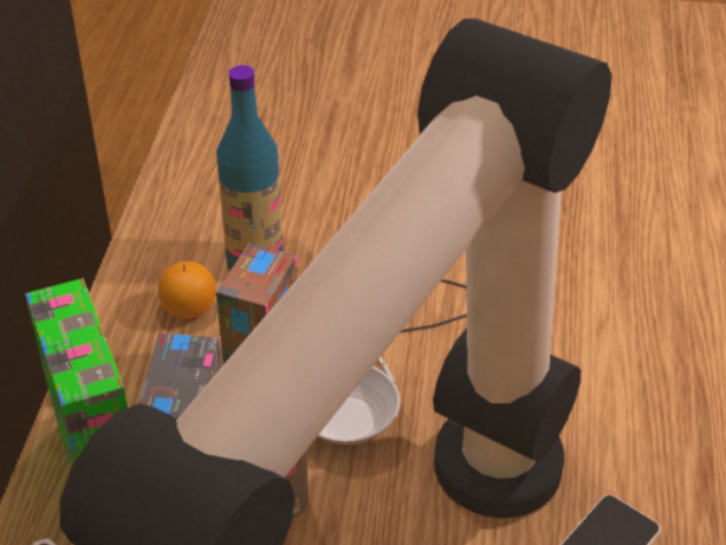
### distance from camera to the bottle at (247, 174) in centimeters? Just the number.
151.7

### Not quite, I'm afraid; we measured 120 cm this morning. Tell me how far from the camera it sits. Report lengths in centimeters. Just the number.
120

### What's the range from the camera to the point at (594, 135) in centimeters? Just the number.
81.6

